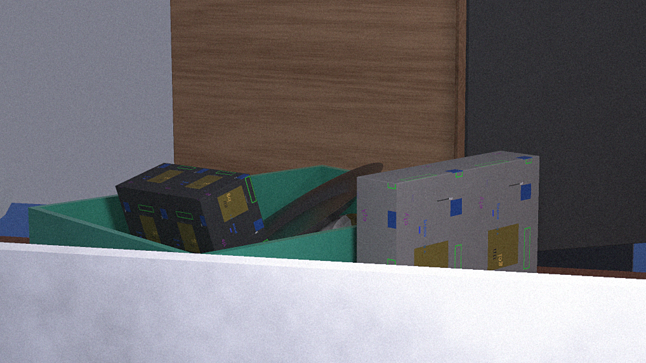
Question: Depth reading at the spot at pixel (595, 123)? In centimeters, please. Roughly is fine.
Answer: 155 cm

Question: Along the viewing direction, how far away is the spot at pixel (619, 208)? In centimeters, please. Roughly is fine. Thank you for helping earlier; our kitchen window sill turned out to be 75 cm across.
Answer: 158 cm

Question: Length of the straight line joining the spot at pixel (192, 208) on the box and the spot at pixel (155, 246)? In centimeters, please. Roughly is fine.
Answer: 9 cm

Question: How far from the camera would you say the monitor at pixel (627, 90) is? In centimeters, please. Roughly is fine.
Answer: 156 cm

